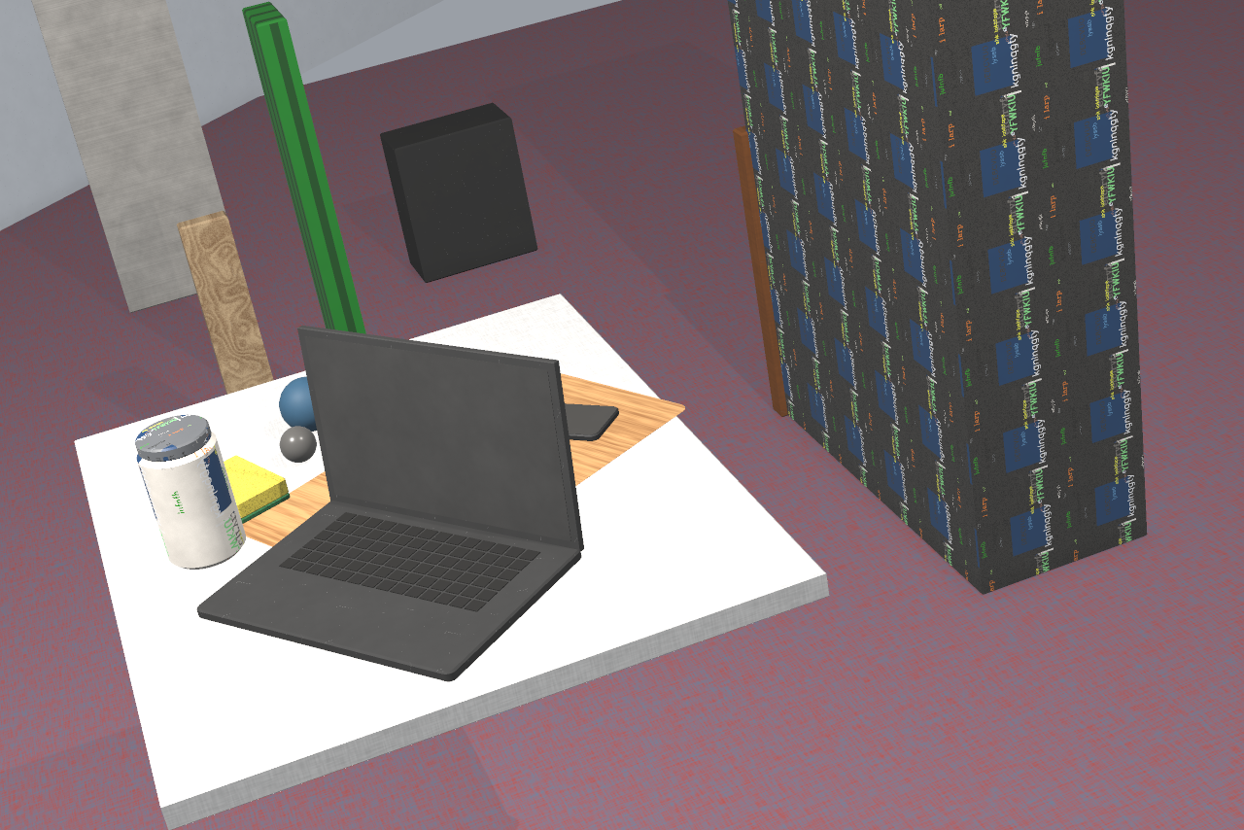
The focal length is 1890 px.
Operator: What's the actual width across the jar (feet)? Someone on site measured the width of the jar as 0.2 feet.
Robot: 0.2 feet
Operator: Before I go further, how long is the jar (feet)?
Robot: 0.4 feet
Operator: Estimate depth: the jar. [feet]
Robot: 4.8 feet
